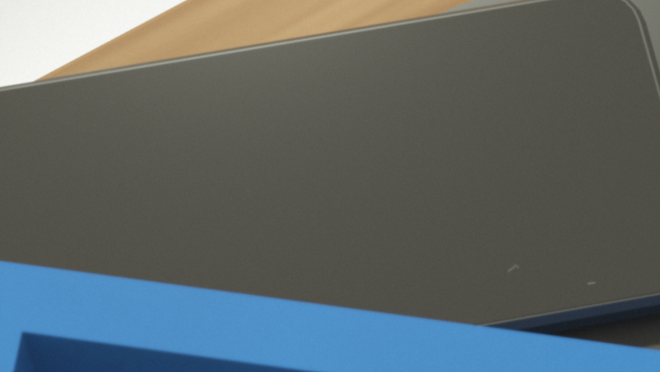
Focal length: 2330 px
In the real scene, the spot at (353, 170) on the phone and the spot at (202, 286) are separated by 4 cm, point to point.
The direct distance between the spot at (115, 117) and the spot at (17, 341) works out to 14.6 cm.
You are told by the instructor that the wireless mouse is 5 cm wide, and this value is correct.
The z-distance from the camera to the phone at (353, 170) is 47.4 cm.
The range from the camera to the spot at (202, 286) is 46.3 cm.
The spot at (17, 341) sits 33.8 cm from the camera.
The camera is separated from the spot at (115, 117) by 47.9 cm.
